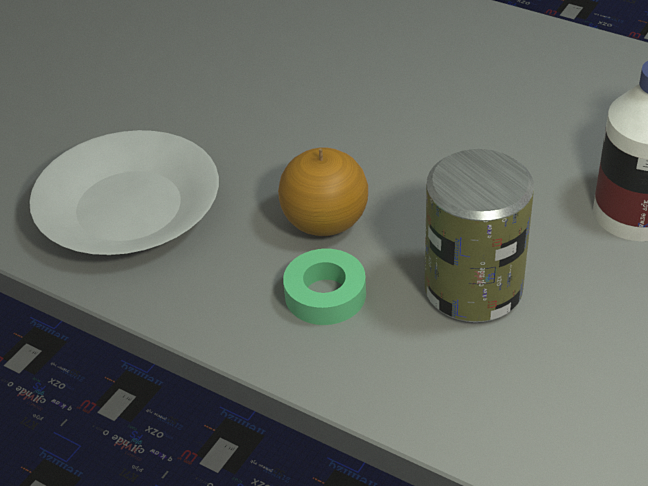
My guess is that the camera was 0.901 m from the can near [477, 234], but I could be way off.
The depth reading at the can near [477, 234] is 0.755 m.
